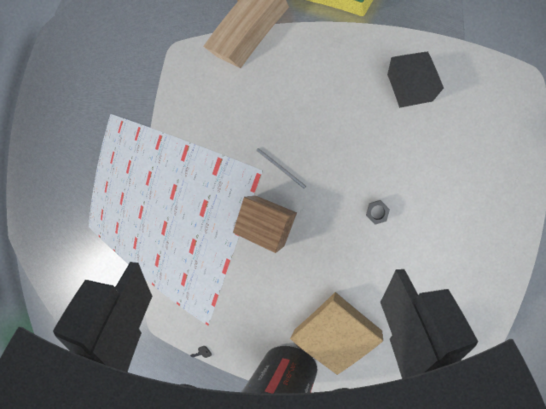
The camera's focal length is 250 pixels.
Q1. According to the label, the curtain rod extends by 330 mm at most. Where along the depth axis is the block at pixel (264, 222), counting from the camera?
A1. 218 mm

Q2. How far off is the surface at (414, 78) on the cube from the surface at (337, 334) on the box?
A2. 239 mm

